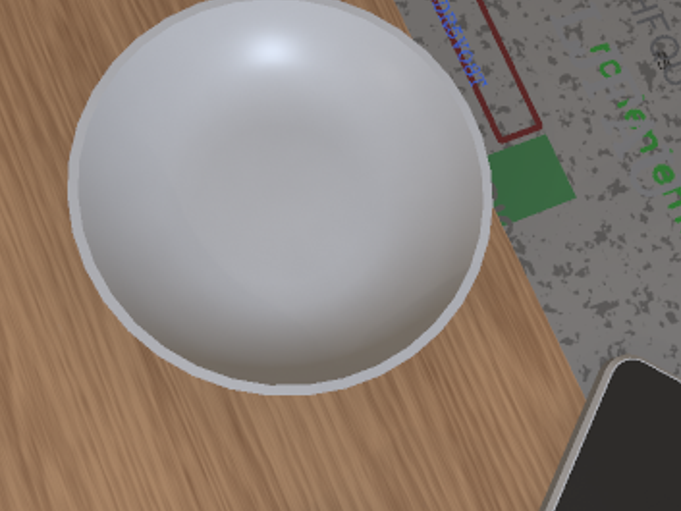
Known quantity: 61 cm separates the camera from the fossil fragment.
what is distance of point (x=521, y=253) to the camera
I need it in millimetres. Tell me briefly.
That's 282 millimetres.
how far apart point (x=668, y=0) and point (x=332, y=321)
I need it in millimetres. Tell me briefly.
~180 millimetres
